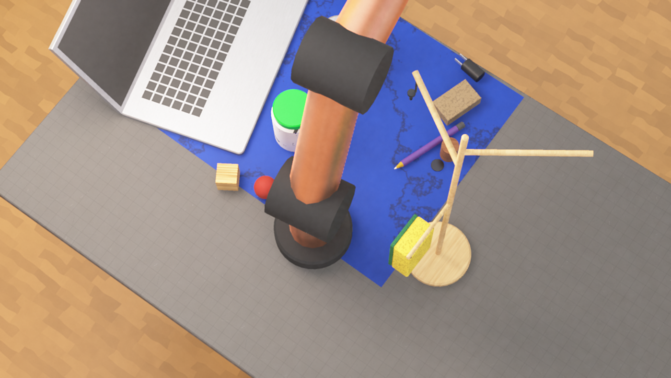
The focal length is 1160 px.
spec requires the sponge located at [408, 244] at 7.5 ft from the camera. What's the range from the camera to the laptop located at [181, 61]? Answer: 6.8 ft
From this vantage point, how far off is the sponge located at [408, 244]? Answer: 5.5 ft
